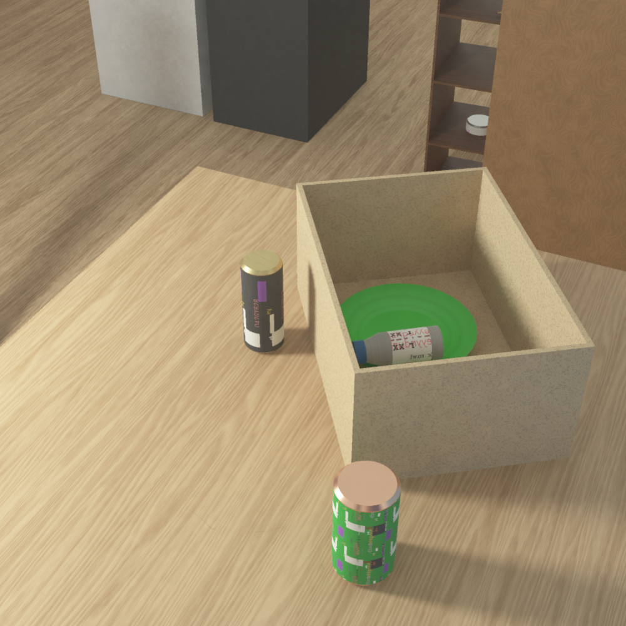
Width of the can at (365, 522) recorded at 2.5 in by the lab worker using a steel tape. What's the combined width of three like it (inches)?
7.5 in.
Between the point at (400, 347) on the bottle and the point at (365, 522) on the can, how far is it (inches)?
12.8 in.
